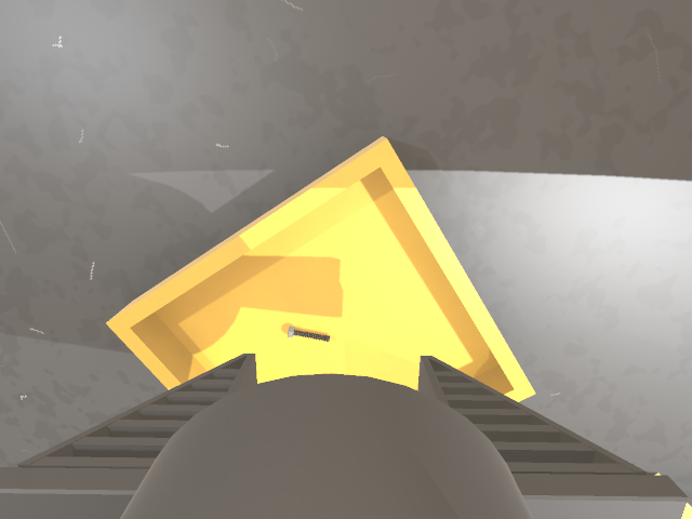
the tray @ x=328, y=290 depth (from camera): 16.4 cm
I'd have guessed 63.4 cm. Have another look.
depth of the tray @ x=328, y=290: 16.4 cm
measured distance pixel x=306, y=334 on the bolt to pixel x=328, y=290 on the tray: 2.1 cm
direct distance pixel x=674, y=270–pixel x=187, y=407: 18.8 cm
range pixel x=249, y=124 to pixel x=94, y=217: 7.4 cm
